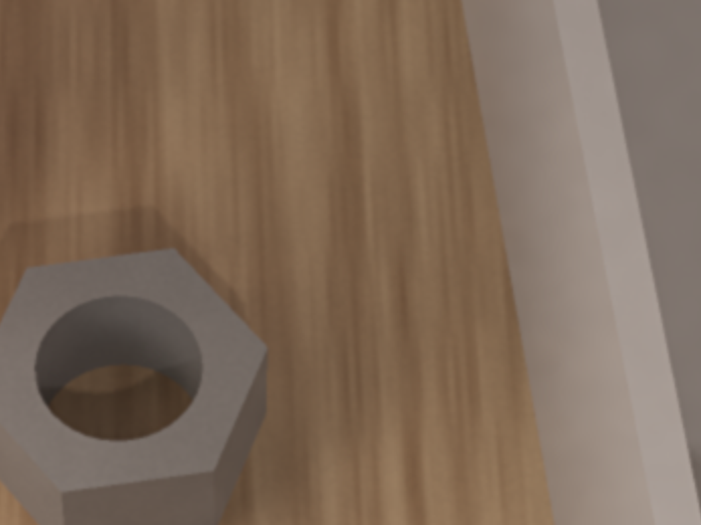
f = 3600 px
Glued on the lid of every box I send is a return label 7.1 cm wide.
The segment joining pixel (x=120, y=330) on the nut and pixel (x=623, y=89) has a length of 7.8 cm.
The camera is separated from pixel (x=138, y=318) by 45 cm.
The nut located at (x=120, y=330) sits 45.3 cm from the camera.
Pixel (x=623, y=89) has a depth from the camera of 48.2 cm.
